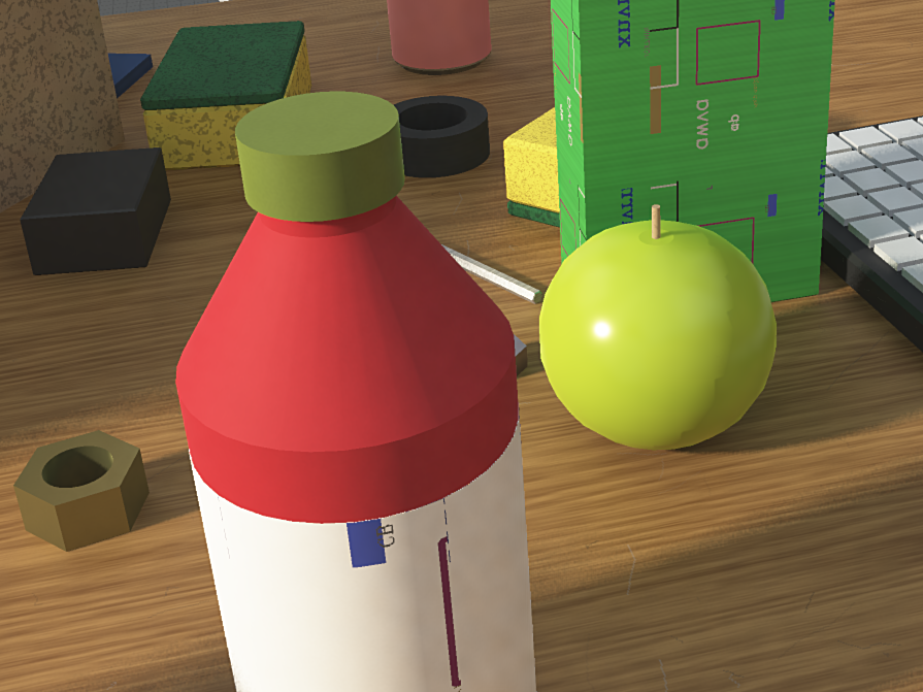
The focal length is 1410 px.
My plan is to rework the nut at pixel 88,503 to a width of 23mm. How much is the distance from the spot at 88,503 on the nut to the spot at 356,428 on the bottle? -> About 184mm
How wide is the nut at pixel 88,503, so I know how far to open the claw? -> About 36mm
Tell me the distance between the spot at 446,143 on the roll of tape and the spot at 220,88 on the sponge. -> About 107mm
